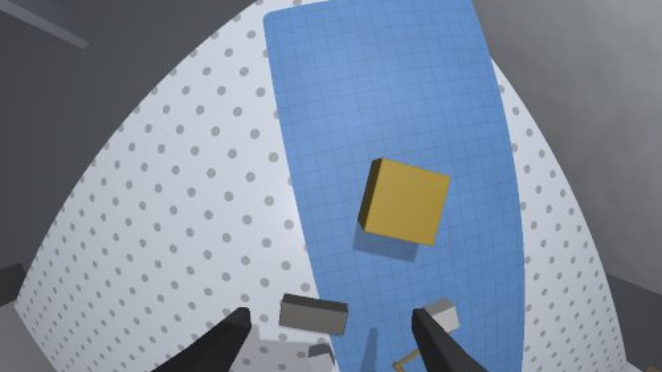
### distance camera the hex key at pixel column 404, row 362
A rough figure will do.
Depth: 28 cm.

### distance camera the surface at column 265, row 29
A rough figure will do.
The depth is 27 cm.

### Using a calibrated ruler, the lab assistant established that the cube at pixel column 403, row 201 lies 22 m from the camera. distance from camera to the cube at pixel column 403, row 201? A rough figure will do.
That 22 m doesn't fit this picture. I'd estimate 22 cm.

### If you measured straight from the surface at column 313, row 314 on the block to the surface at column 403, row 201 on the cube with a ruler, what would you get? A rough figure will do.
I get 13 cm.

